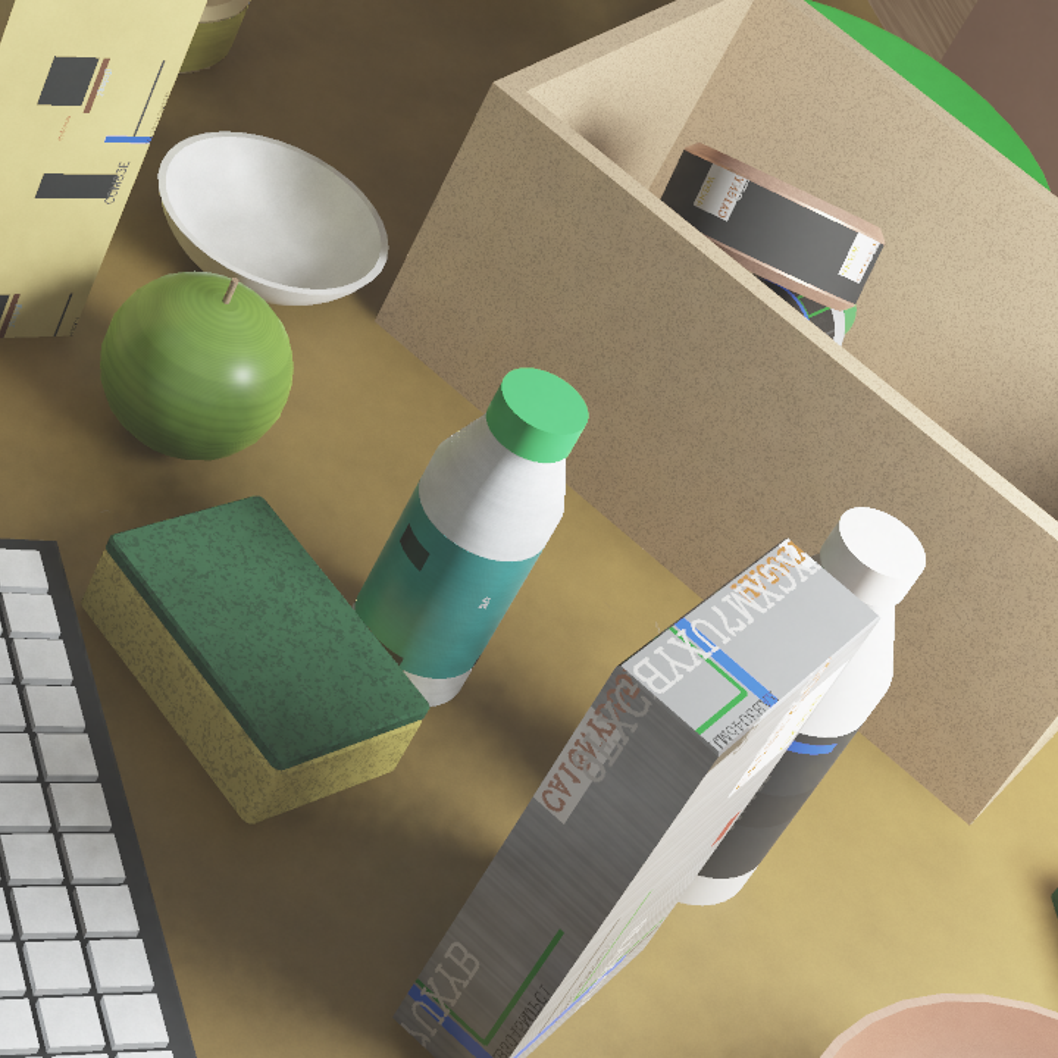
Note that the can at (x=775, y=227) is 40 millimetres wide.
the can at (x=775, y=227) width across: 40 millimetres
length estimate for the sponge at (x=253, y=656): 126 millimetres
